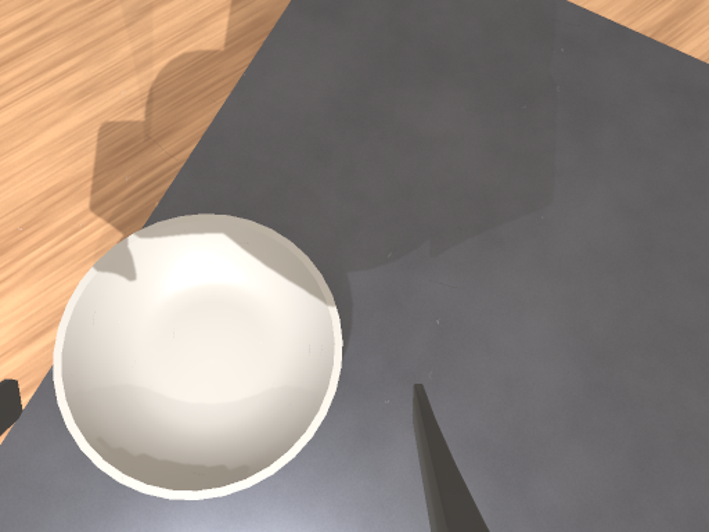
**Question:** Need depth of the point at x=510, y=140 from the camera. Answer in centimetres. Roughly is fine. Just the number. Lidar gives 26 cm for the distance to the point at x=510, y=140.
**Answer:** 26

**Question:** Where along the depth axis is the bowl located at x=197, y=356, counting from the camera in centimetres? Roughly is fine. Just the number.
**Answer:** 22

